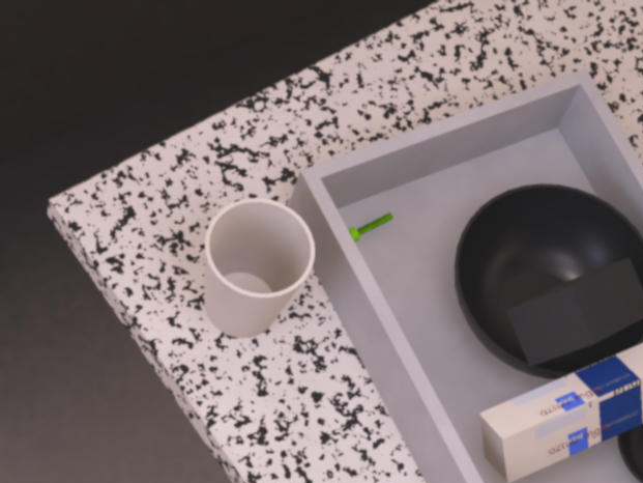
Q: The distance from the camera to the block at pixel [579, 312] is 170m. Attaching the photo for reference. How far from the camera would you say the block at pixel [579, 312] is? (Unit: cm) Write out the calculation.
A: 170m can't be right, so I'll go by the picture.
Physical size ≈ 10.2 cm
Edge pixels: (519, 338), (641, 286)
Size in the image = √((641 − 519)² + (338 − 286)²) = 133 px
Focal length ≈ 2290 px
Distance from the camera = focal length × physical size / size in the image = 2290 × 10.2 / 133 = 175.6 cm
